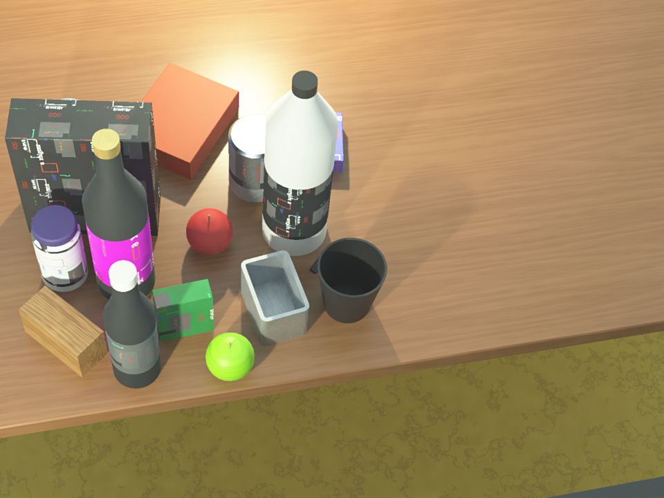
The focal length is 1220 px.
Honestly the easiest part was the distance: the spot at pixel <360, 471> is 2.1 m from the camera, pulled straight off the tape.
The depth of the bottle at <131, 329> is 1.31 m.
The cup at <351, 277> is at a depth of 1.5 m.
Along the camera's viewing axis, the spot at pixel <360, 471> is 2.1 m out.
